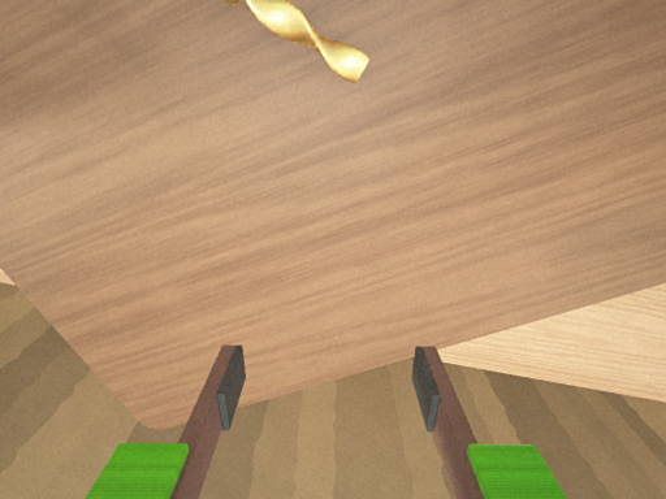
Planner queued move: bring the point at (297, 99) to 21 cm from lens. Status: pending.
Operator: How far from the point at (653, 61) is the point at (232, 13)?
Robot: 18.2 cm
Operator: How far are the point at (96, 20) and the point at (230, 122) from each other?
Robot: 6.5 cm
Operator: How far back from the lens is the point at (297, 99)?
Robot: 15.6 cm
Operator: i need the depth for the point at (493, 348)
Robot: 21.9 cm
